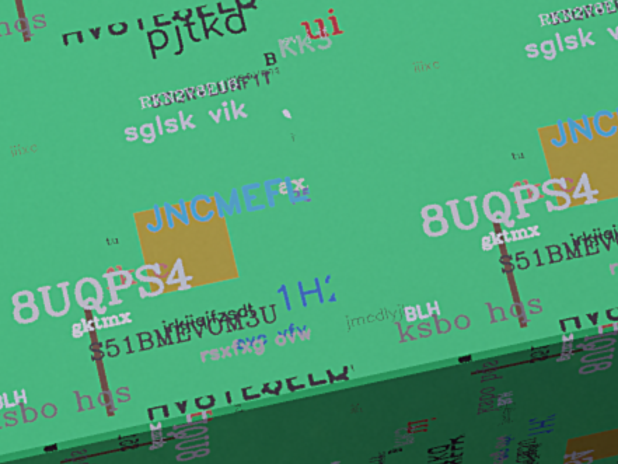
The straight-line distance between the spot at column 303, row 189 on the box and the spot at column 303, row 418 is 3.1 cm.
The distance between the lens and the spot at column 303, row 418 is 52.8 cm.
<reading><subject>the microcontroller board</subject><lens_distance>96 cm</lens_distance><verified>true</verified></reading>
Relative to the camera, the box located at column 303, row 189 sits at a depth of 53.1 cm.
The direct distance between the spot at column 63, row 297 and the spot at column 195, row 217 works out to 2.1 cm.
